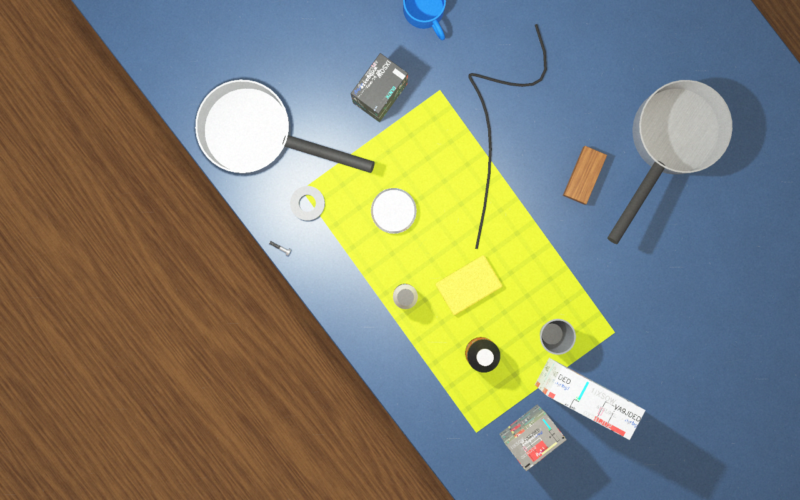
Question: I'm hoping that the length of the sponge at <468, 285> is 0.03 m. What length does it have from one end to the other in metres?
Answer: 0.11 m.

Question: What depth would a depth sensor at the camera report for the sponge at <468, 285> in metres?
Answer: 2.77 m.

